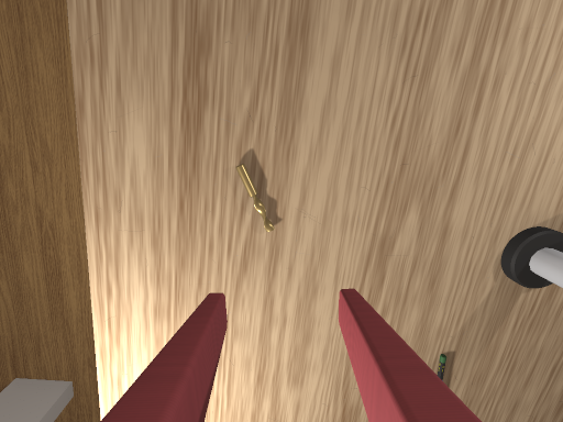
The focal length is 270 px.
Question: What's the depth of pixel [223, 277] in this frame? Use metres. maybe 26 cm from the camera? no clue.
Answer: 0.396

